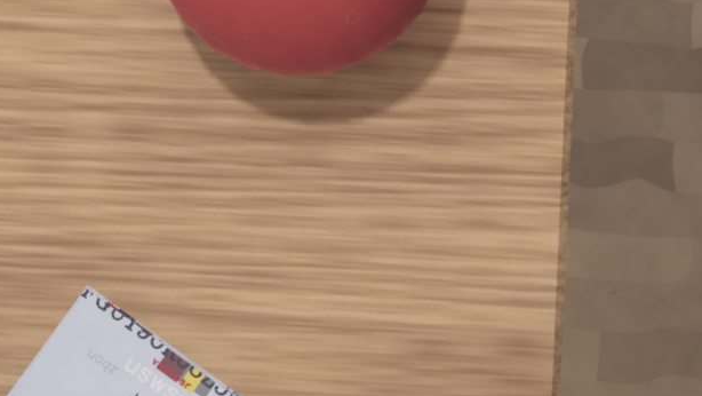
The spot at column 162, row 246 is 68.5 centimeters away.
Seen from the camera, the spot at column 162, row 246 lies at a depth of 68.5 centimeters.
